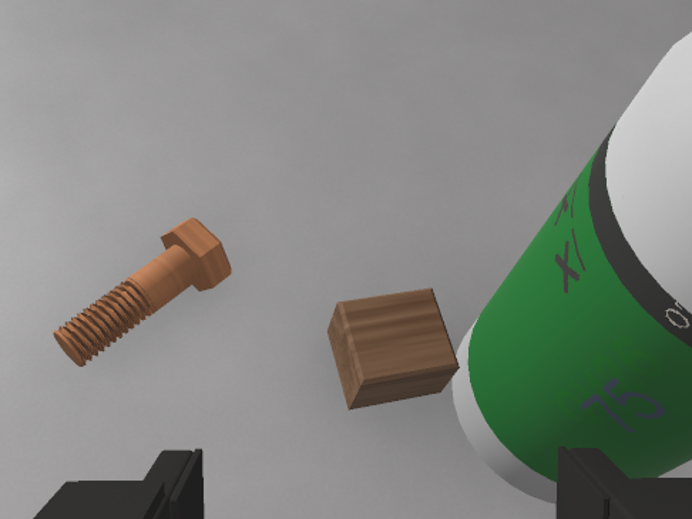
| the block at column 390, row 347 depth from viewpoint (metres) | 0.198 |
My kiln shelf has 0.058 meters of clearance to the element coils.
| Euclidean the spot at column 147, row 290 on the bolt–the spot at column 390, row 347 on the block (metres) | 0.065 |
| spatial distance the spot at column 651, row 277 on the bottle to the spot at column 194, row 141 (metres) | 0.158 |
